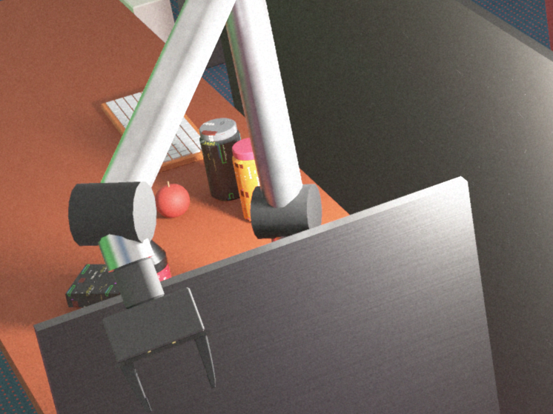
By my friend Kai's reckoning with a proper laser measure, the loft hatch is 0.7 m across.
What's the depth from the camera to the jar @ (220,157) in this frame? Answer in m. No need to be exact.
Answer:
It's about 3.5 m away.
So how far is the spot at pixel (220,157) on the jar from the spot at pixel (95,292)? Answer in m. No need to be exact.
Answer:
Around 0.4 m, point to point.
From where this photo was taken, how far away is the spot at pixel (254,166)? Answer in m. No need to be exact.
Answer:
Depth: 3.4 m.
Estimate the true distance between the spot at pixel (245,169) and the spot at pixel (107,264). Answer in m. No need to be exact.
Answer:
They're about 0.8 m apart.
